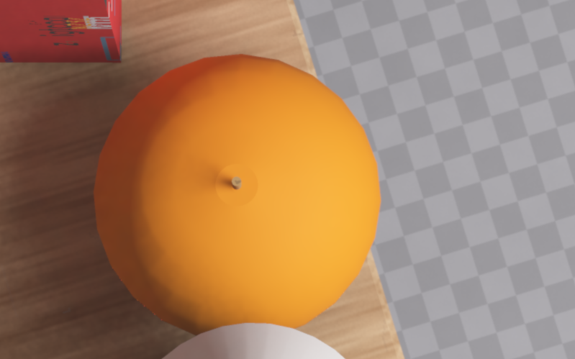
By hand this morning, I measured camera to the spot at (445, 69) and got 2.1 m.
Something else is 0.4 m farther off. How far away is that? 2.5 m
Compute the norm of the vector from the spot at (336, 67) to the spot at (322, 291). 0.988 m
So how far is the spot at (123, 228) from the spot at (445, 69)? 1.002 m
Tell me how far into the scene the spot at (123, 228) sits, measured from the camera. 1.111 m
